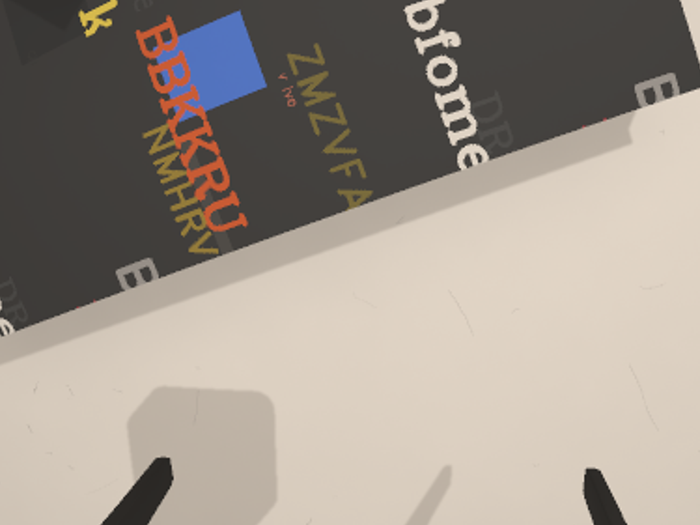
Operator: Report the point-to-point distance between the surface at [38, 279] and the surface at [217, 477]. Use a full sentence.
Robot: Measured in 3D, the distance from the surface at [38, 279] to the surface at [217, 477] is 9.1 cm.
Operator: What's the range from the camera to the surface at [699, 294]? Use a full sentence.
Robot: The camera is separated from the surface at [699, 294] by 18.6 cm.
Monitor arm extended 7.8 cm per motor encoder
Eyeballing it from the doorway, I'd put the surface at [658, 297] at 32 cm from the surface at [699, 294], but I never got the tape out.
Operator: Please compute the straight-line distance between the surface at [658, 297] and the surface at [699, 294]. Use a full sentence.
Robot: The straight-line distance between the surface at [658, 297] and the surface at [699, 294] is 1.4 cm.
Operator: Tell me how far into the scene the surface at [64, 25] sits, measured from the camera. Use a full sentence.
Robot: The surface at [64, 25] is at a depth of 14.7 cm.
